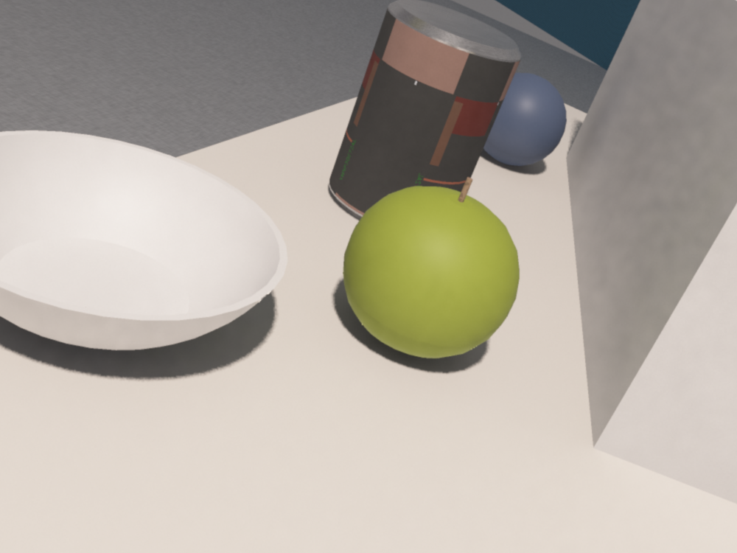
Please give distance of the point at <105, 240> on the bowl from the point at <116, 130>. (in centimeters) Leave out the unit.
171.6
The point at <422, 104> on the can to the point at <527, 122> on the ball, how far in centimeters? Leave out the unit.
18.8
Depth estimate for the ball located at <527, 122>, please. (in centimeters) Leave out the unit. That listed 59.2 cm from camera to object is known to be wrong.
59.9
